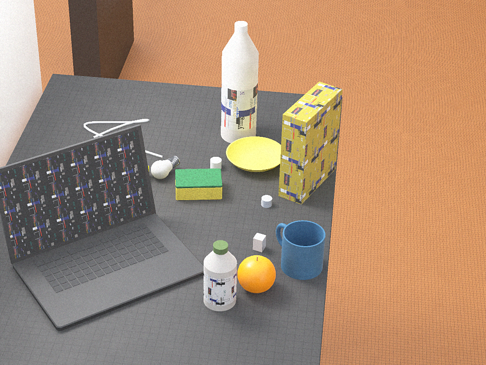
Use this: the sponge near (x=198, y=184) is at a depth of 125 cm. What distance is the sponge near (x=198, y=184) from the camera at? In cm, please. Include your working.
Distance from the camera = 125.0 cm (from the question)
Answer: 125.0 cm
